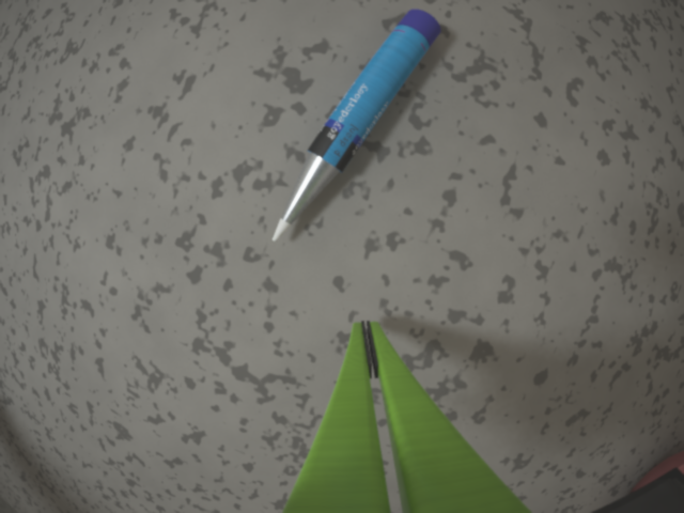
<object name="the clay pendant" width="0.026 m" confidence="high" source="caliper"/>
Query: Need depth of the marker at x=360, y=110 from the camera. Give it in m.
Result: 0.136
